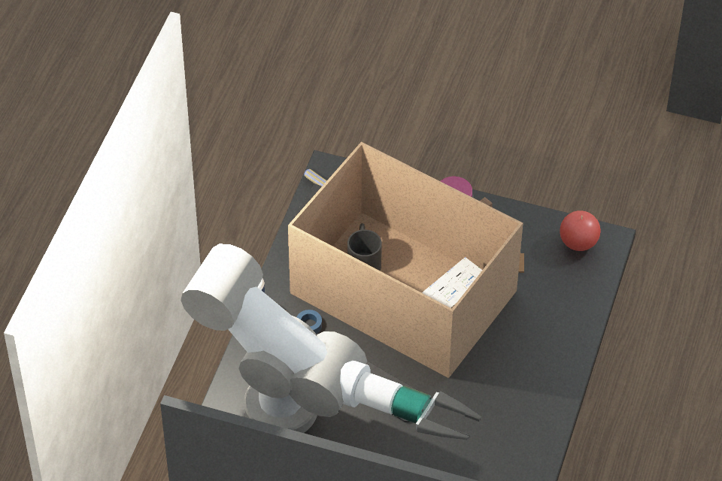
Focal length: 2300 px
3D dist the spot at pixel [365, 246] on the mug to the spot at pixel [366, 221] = 0.09 m.
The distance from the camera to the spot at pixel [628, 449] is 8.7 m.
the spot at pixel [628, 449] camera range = 8.7 m.
